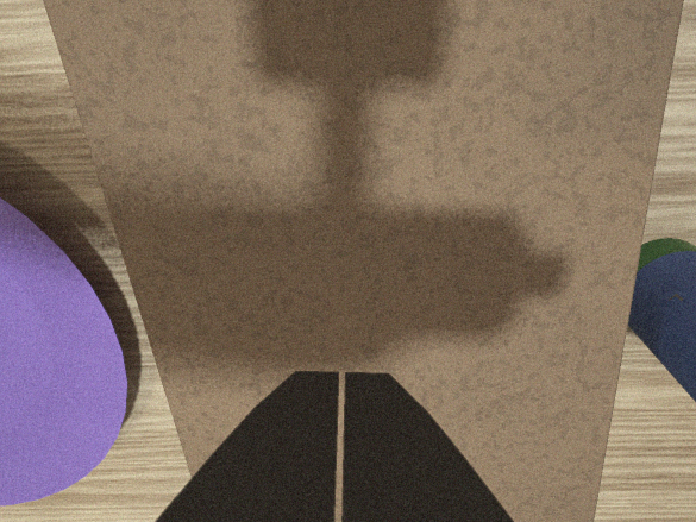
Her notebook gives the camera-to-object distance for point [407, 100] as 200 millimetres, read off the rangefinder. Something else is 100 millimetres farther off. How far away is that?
300 millimetres.

